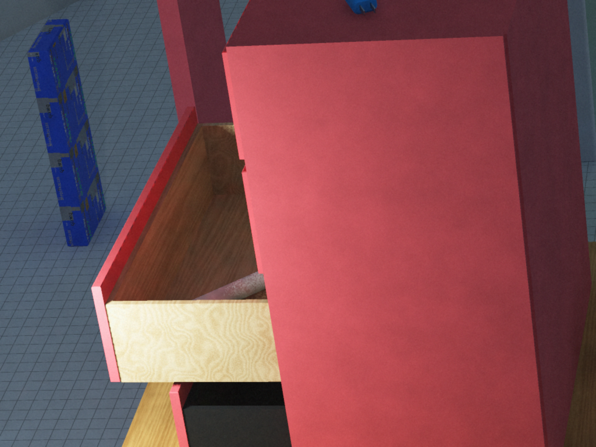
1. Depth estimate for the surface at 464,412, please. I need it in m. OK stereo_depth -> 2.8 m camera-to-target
2.8 m
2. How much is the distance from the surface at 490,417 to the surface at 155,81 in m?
3.61 m
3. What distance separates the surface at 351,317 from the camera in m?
2.76 m
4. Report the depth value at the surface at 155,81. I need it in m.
6.3 m
